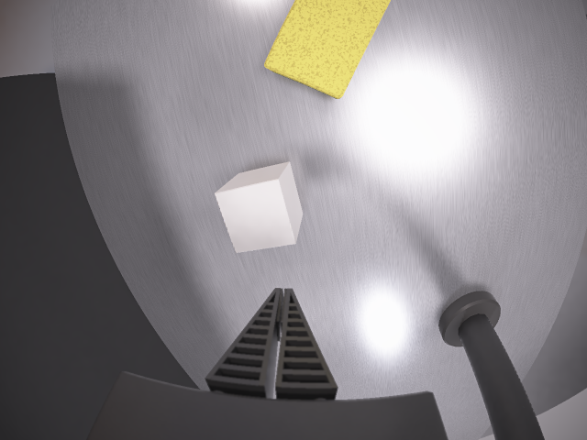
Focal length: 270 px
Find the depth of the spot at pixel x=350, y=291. approximately 0.297 metres
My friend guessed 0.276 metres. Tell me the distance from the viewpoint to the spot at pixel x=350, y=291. approximately 0.297 metres
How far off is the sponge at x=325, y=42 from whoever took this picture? approximately 0.168 metres
